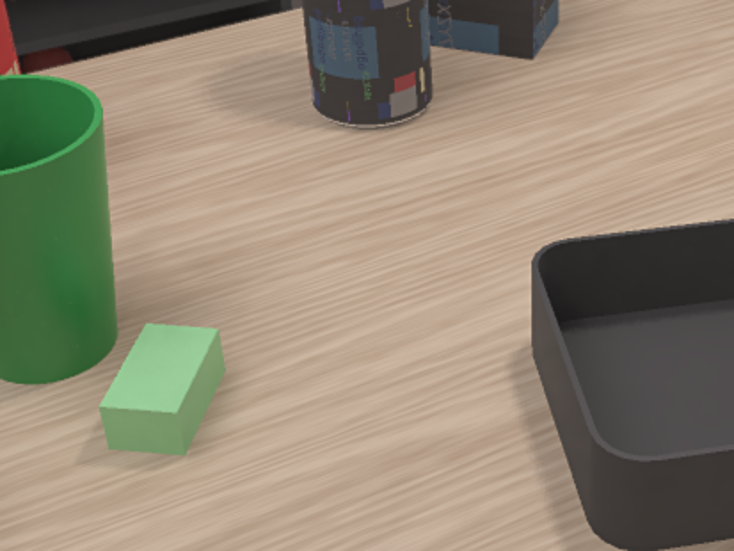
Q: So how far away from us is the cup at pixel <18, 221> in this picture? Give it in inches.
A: 22.1 in
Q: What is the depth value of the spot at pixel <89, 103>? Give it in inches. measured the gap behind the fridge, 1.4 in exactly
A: 23.4 in
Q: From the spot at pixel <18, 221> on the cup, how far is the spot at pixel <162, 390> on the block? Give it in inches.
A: 3.3 in
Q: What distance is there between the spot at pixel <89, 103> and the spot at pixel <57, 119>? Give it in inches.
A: 1.1 in
